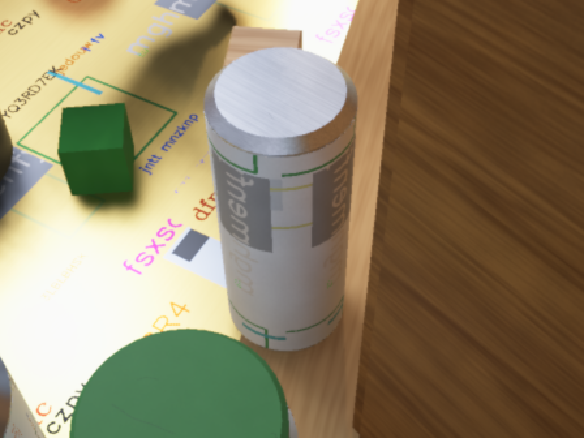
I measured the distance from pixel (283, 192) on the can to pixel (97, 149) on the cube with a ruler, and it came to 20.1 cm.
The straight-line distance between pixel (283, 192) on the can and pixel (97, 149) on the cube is 20.1 cm.
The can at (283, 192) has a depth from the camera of 36.6 cm.
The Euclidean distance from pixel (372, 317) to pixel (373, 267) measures 3.3 cm.
